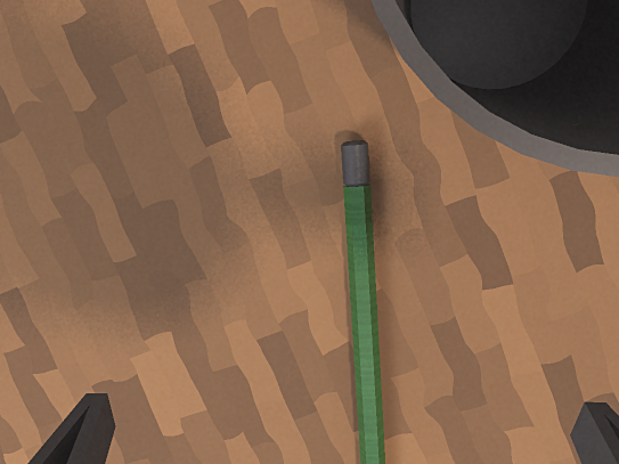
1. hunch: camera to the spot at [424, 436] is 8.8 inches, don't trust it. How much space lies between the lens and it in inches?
Around 8.5 inches.
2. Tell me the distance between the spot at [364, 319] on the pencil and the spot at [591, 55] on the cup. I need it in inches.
Around 4.1 inches.
